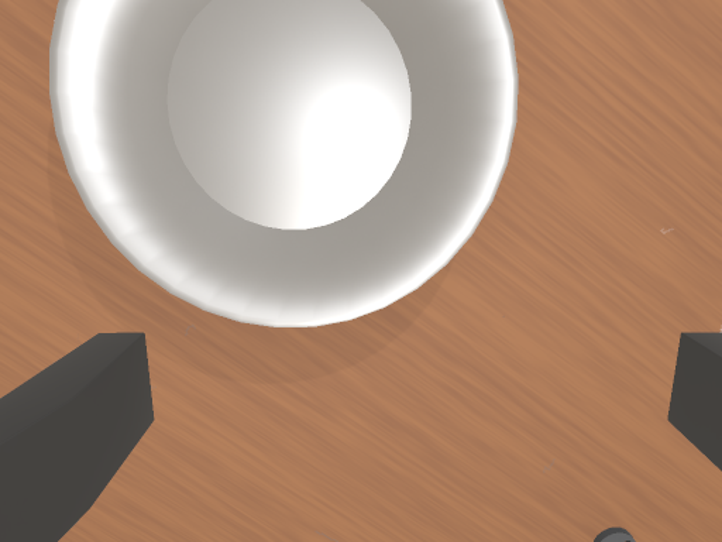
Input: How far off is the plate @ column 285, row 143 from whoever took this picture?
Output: 7.9 inches
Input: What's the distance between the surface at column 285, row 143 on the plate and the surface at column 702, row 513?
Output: 9.5 inches
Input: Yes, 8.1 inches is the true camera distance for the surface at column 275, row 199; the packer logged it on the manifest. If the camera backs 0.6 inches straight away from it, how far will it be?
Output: 8.7 inches
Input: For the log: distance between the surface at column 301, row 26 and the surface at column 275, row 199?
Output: 2.5 inches
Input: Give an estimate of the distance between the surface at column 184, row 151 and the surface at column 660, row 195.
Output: 7.2 inches
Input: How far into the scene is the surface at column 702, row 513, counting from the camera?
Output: 9.5 inches
